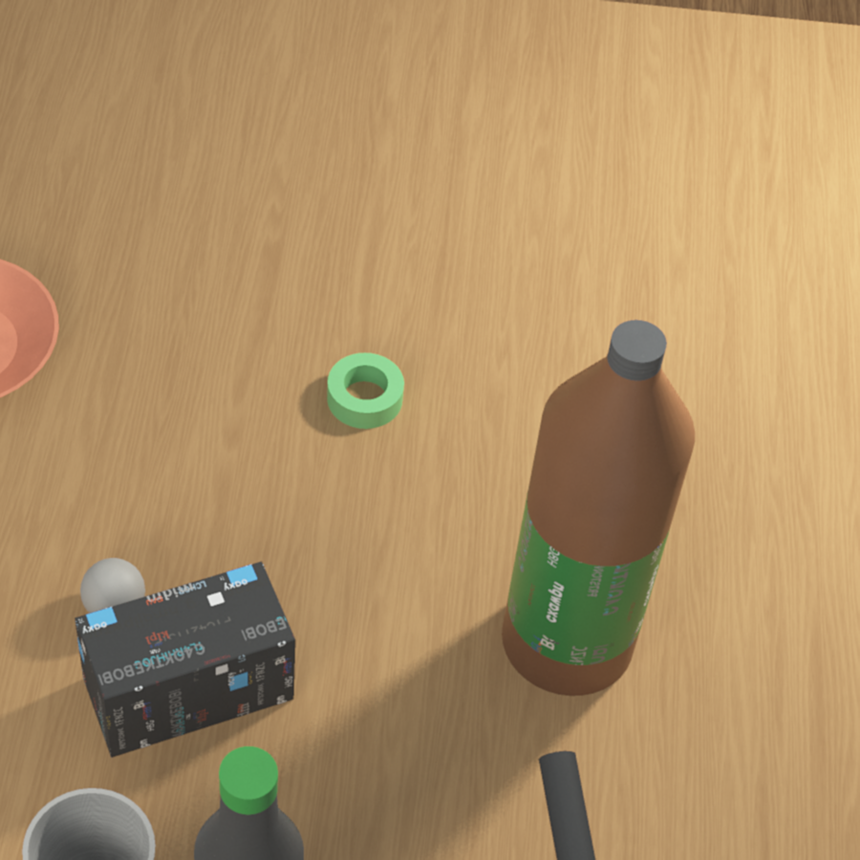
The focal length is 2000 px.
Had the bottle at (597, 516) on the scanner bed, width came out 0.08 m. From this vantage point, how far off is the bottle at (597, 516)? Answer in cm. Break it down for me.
Actual span ~ 8.0 cm, as given
Edges: (528, 486), (669, 527)
Apparent span = sqrt((669 - 528)**2 + (527 - 486)**2) = 147 px
Distance = focal length * actual span / apparent span = 2000 * 8.0 / 147 = 108.8 cm
